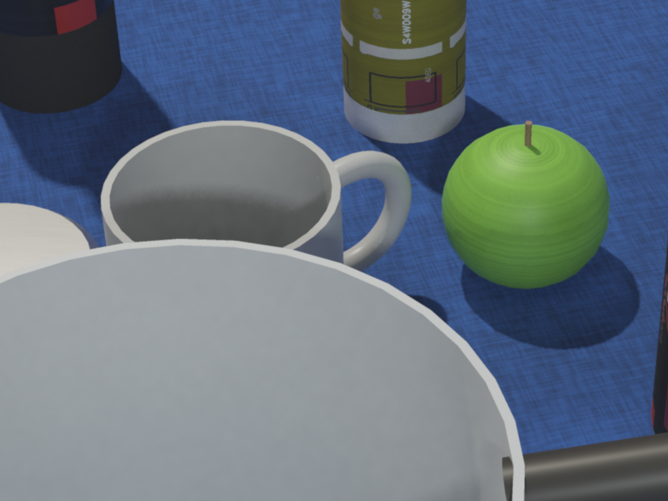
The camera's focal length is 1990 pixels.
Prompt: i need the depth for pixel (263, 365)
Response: 64 centimetres

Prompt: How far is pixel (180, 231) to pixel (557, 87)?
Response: 21 centimetres

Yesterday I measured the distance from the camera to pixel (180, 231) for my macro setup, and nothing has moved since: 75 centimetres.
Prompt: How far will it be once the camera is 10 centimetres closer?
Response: 65 centimetres

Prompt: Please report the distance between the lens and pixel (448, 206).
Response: 75 centimetres

